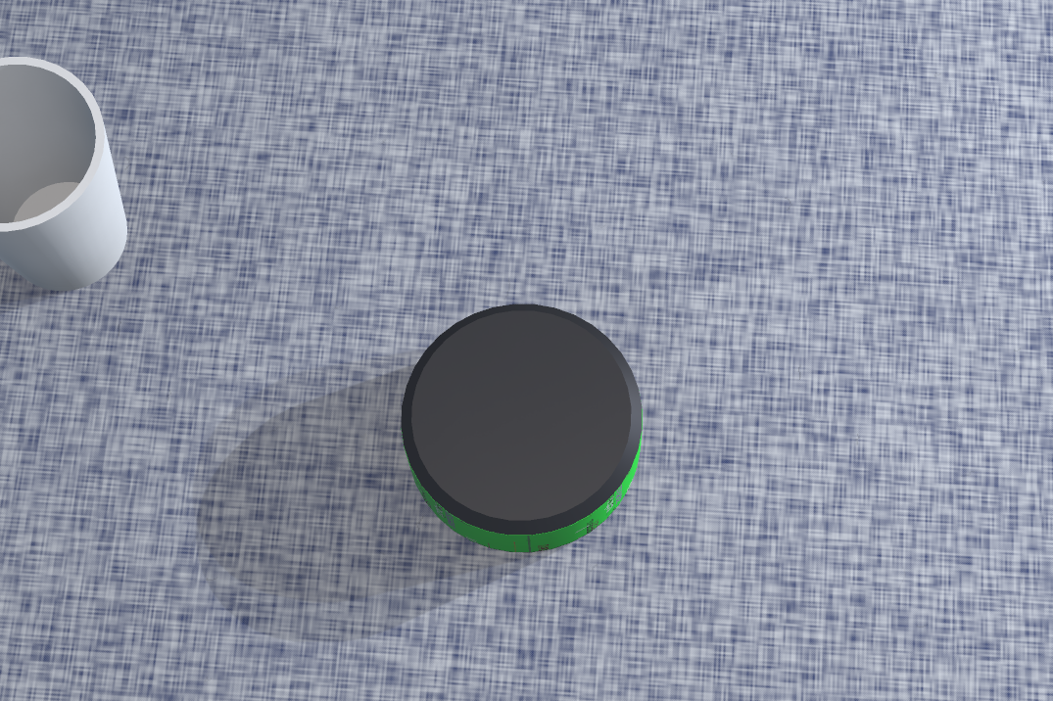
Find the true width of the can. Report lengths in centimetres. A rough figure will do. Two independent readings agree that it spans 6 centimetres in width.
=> 6 centimetres
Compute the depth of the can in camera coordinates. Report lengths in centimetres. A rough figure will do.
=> 51 centimetres
